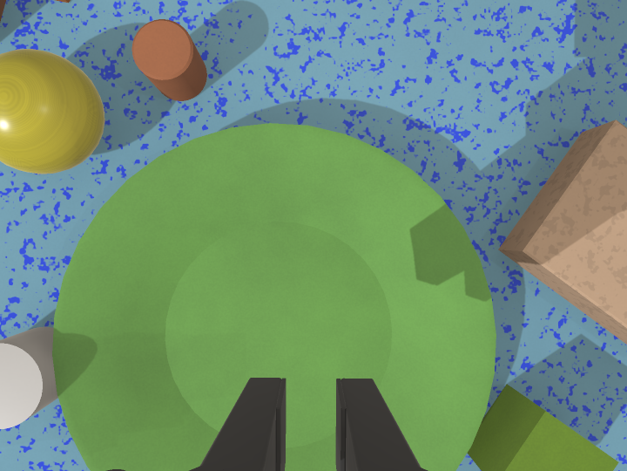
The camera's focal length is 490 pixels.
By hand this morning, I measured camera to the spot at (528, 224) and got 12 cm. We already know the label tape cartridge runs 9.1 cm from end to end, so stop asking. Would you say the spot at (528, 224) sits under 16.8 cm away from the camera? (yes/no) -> yes
